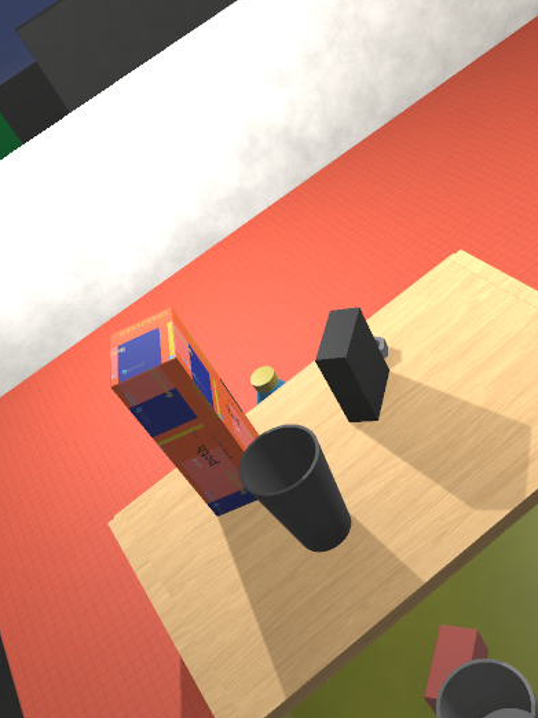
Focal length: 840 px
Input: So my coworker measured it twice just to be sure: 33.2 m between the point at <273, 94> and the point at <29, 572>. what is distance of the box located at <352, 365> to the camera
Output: 30.8in
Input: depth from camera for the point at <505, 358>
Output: 32.1in
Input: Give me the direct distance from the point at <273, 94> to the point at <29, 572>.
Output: That 33.2 m doesn't fit this picture. I'd estimate 33.2in.
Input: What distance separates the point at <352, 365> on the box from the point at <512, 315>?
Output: 7.4in
